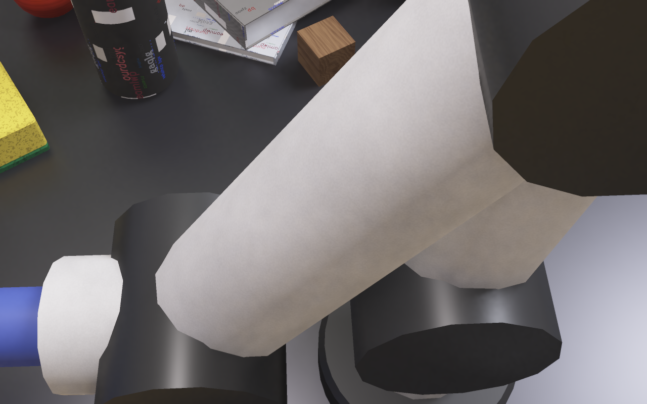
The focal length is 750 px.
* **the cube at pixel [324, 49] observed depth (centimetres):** 59
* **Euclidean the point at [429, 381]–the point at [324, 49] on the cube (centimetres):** 31
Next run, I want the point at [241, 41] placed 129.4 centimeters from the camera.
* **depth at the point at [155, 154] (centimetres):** 57.7
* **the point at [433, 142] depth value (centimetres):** 23.1
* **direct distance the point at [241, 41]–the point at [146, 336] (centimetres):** 33.6
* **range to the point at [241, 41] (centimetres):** 61.9
